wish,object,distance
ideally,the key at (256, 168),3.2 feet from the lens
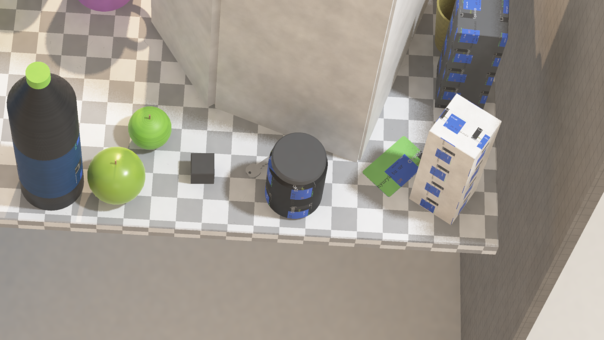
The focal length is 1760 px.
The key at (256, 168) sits 8.1 feet from the camera.
